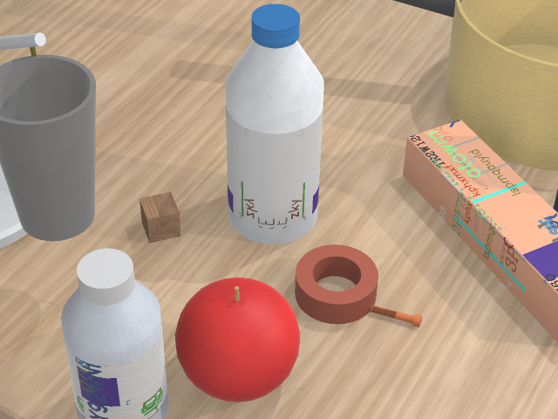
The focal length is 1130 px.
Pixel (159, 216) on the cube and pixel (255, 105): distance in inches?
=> 4.6
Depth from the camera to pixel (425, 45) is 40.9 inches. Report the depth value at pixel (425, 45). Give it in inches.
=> 40.9
